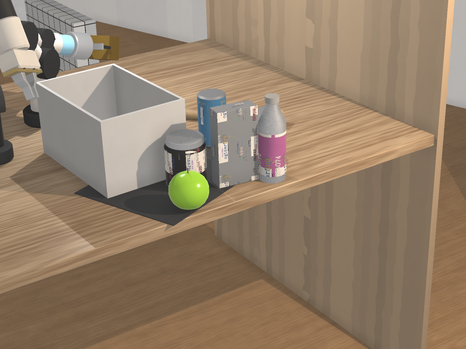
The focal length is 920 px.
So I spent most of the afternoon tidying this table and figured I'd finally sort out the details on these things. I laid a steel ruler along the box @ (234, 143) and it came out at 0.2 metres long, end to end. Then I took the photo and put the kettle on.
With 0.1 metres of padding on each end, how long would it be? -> 0.4 metres
